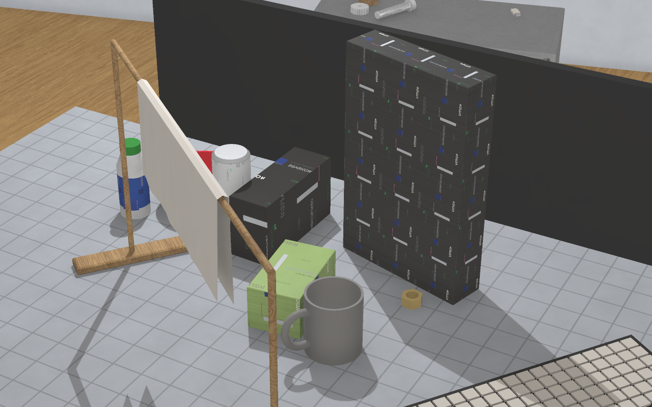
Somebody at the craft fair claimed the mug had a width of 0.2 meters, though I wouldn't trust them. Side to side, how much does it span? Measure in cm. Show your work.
Distance ≈ 145.5 cm
Edge pixels: (285, 319), (363, 321)
Size in the image = √((363 − 285)² + (321 − 319)²) = 78 px
Focal length ≈ 1220 px
True size = distance × size in the image ÷ focal length = 145.5 × 78 ÷ 1220 = 9.3 cm
